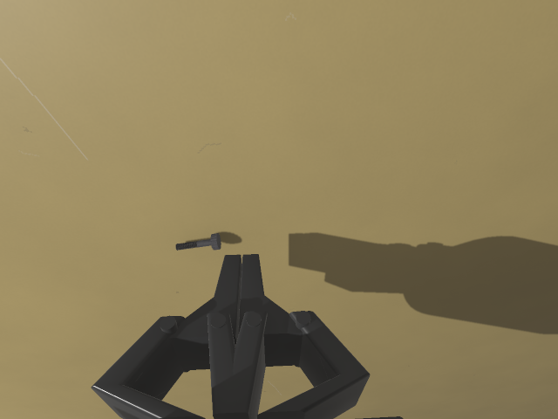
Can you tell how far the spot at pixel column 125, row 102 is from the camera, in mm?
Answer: 94 mm.
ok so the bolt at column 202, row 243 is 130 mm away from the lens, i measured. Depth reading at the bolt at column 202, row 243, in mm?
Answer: 130 mm.
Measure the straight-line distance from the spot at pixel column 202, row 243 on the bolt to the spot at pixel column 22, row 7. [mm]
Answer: 91 mm.
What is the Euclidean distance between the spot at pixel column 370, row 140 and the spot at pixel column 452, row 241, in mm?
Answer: 75 mm.
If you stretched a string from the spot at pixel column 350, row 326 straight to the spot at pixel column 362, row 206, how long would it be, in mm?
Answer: 104 mm.
